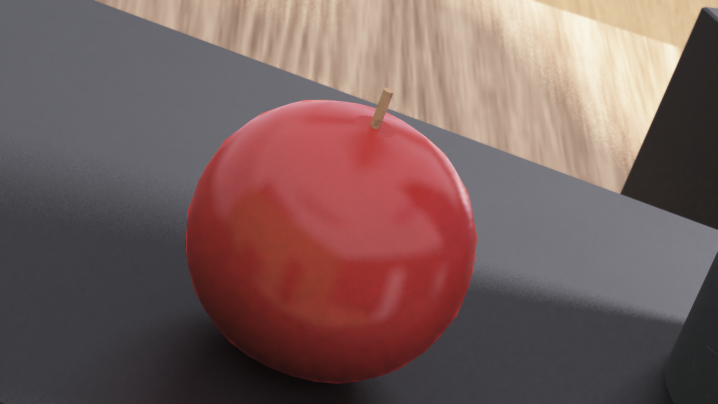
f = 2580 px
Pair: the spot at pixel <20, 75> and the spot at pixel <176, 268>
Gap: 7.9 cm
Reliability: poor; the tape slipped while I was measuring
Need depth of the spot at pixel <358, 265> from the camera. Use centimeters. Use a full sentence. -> Relative to the camera, the spot at pixel <358, 265> sits at a depth of 60.2 cm.
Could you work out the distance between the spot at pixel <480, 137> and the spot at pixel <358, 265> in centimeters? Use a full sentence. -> As the crow flies, the spot at pixel <480, 137> to the spot at pixel <358, 265> is 97.9 cm.
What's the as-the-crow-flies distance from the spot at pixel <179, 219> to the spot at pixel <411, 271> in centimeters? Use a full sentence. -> The spot at pixel <179, 219> and the spot at pixel <411, 271> are 10.5 cm apart.
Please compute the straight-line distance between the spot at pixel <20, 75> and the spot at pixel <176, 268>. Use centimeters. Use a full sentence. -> From the spot at pixel <20, 75> to the spot at pixel <176, 268> it is 9.9 cm.
